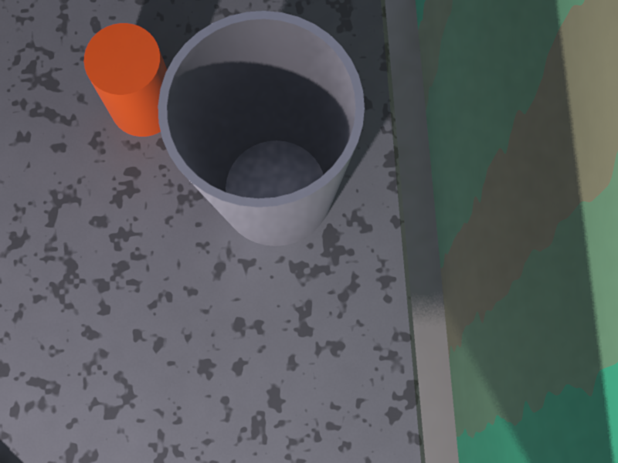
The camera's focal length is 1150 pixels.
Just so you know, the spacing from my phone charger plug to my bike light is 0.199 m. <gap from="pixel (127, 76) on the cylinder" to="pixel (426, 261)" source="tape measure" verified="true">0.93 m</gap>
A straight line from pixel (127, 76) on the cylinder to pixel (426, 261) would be 0.93 m long.
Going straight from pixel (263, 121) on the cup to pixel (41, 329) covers 0.121 m.
